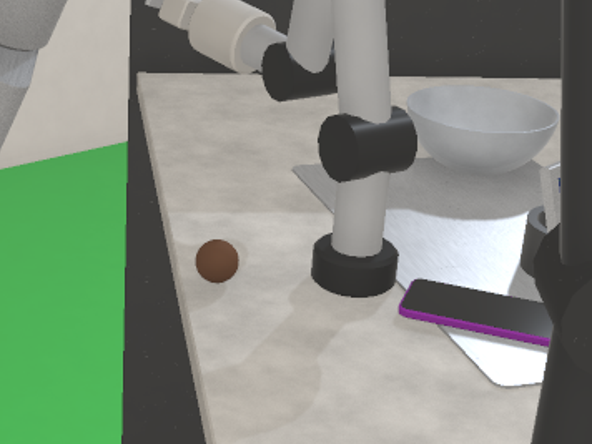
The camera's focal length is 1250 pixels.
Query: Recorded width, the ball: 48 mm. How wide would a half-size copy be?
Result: 24 mm.
